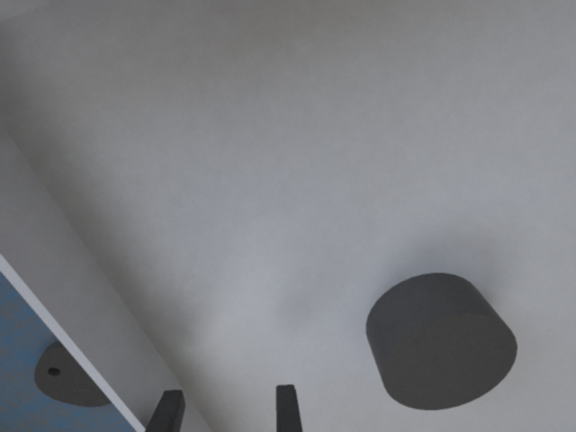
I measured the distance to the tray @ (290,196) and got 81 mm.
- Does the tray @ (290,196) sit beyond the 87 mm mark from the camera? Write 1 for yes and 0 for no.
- 0
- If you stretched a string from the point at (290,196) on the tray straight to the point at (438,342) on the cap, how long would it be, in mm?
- Straight line: 47 mm.
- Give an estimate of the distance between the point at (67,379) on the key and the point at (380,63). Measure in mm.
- 110 mm
